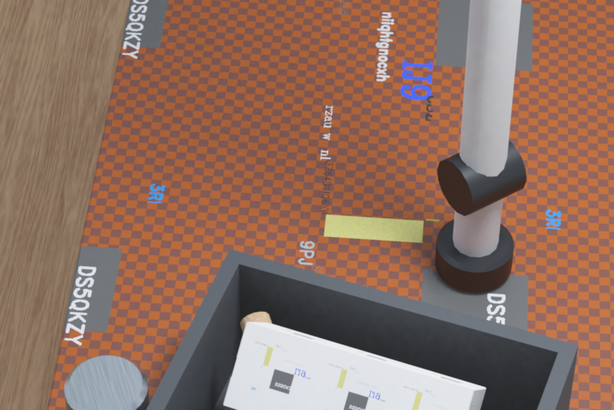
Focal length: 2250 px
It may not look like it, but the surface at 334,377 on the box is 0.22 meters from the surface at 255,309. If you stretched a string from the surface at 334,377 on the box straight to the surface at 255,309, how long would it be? 0.22 meters
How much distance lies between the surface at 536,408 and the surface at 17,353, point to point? 1.54 meters
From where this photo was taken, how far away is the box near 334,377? 2.15 meters
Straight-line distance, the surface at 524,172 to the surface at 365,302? 0.24 meters
